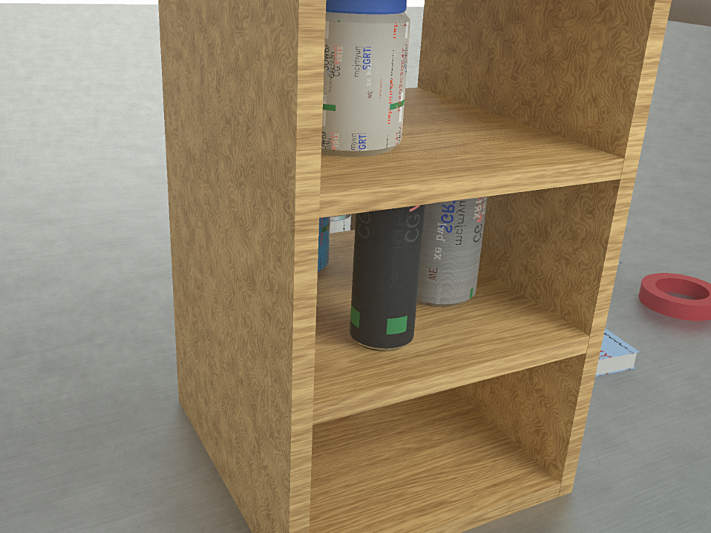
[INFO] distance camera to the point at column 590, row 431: 82.2 cm
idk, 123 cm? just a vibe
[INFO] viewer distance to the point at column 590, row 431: 82.2 cm
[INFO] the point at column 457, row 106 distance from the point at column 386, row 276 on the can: 24.7 cm
